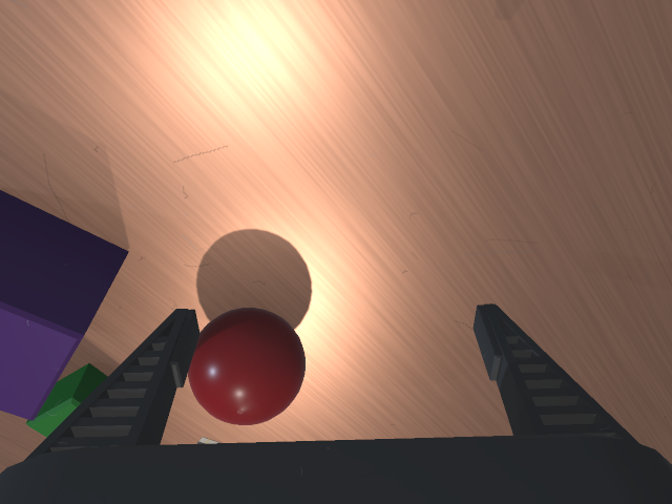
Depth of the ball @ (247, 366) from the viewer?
182mm.
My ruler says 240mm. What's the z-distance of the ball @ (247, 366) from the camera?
240mm.
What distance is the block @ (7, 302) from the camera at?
205mm.
